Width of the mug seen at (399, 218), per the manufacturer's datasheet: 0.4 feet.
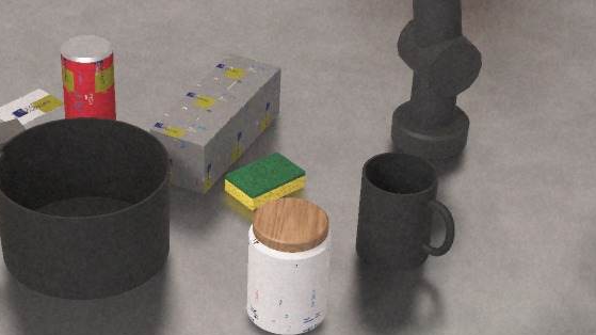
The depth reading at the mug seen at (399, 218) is 5.8 feet.
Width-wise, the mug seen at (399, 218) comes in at 0.4 feet.
